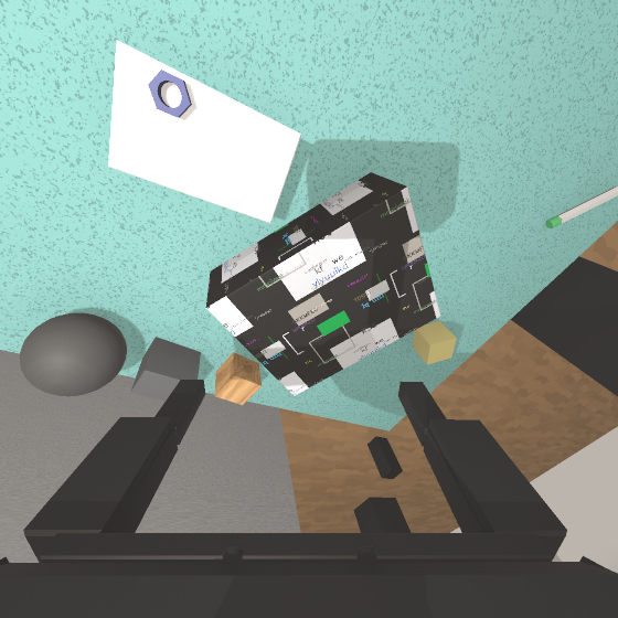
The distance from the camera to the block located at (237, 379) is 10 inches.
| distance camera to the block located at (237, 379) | 10 inches. |
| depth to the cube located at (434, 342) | 12 inches. |
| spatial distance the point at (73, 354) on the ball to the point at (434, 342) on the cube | 12 inches. |
